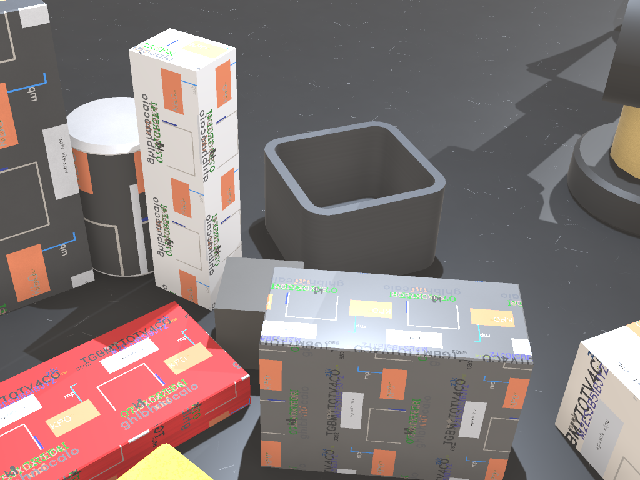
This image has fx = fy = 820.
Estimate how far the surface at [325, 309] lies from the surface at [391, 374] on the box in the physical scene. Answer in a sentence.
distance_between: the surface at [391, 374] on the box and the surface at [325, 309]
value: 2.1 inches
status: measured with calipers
The straight-line distance between the surface at [391, 374] on the box and the surface at [325, 309] is 2.1 inches.
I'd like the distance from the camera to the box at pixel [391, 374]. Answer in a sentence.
Measured from the camera, the box at pixel [391, 374] is 18 inches away.
